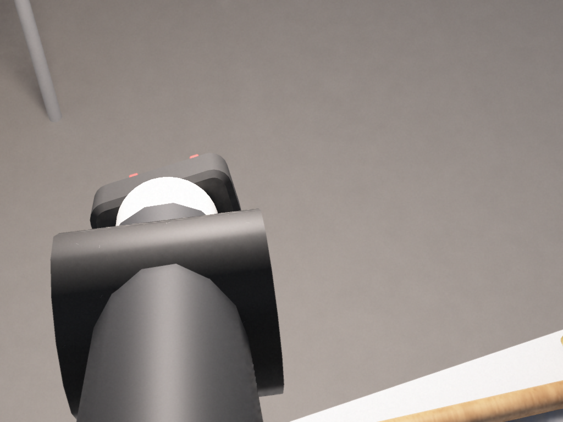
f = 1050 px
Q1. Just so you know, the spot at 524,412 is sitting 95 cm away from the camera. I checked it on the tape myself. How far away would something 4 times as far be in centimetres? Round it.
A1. 380

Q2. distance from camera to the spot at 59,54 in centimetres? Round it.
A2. 233

